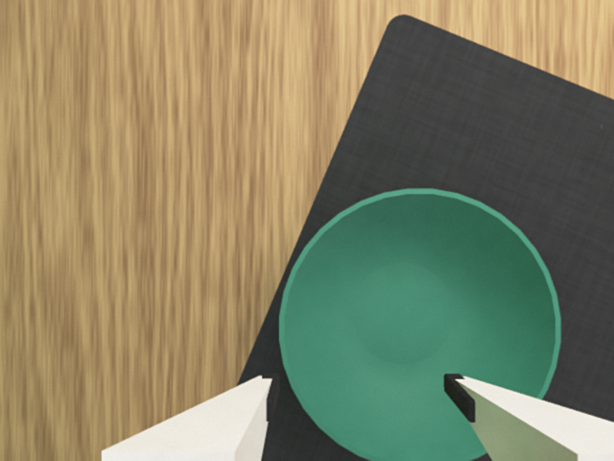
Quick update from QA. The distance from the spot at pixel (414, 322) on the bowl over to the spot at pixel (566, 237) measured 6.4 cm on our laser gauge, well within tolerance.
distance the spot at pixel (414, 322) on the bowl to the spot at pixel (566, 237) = 6.4 cm
